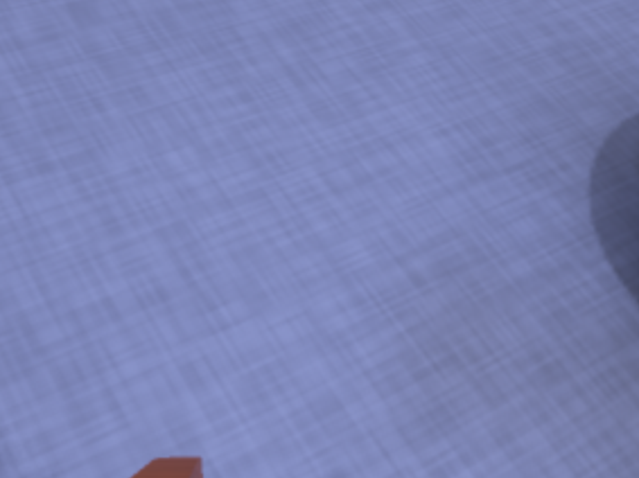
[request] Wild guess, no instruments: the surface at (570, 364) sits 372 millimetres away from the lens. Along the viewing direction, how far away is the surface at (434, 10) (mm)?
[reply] 409 millimetres
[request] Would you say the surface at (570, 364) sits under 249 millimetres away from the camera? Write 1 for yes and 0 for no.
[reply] 0
